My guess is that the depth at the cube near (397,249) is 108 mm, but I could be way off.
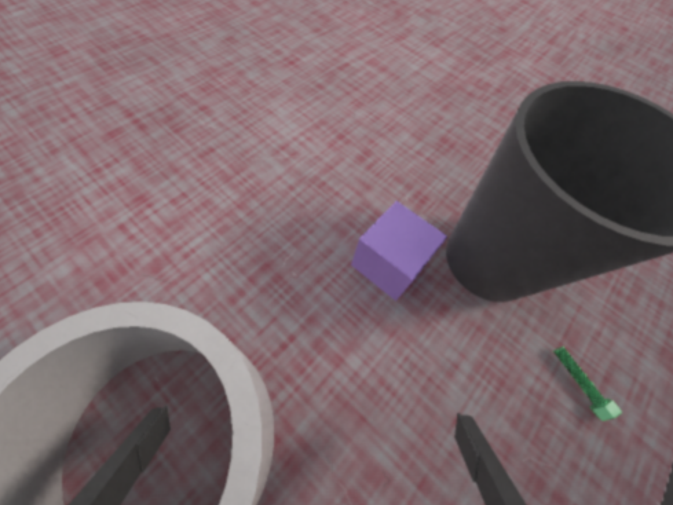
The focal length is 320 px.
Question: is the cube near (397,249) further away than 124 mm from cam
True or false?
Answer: True.

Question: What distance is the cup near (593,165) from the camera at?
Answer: 147 mm.

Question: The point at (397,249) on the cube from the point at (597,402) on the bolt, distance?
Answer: 119 mm.

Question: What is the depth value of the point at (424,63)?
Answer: 271 mm.

